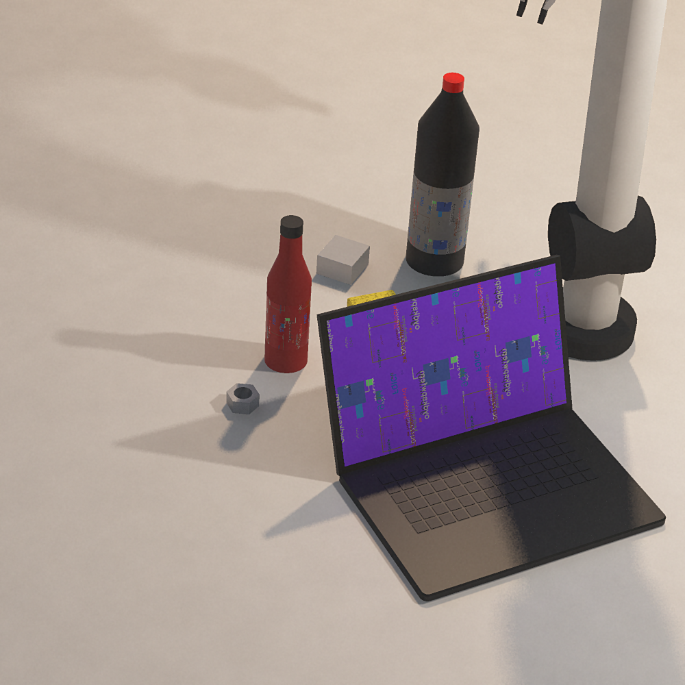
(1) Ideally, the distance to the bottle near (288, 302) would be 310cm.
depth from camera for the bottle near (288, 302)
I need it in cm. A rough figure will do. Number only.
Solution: 235
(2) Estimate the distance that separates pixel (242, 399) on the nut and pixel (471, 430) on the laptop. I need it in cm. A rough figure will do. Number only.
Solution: 31
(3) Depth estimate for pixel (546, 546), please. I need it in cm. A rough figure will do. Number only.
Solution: 217
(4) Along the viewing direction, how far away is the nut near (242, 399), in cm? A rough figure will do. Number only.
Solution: 234
